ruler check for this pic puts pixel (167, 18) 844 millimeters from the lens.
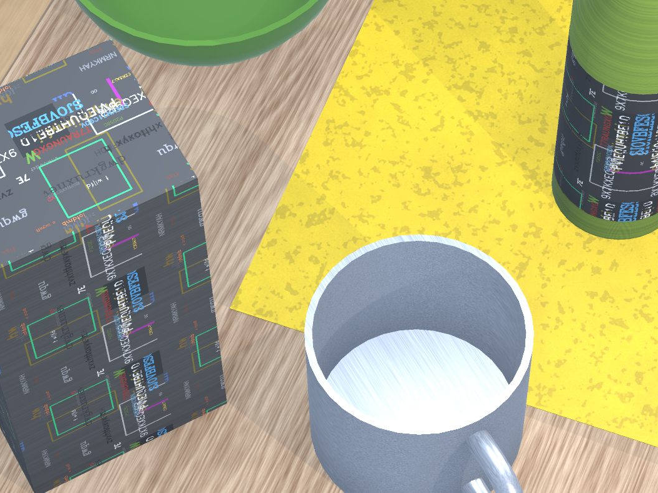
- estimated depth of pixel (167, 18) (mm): 844
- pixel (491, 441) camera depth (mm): 688
